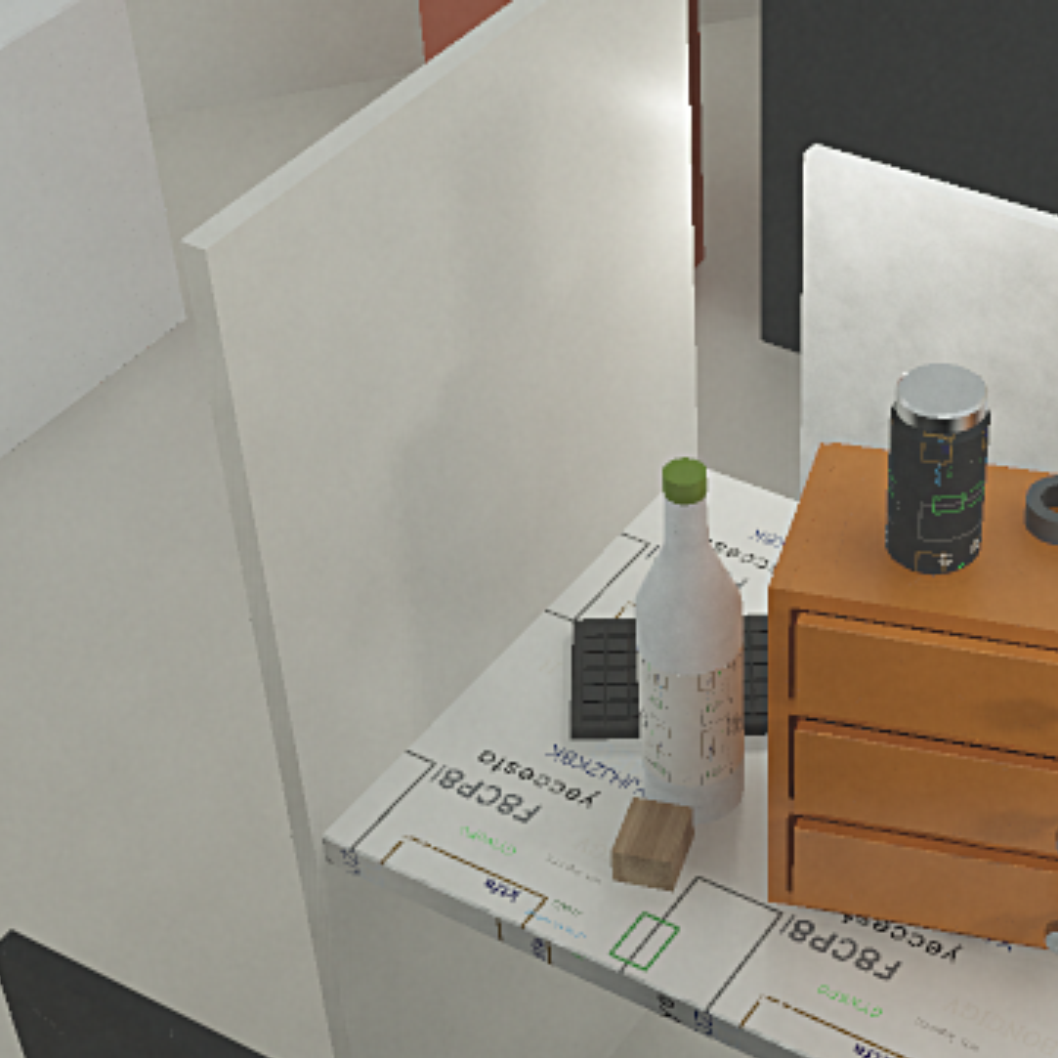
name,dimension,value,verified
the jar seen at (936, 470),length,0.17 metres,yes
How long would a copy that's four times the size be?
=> 0.68 metres
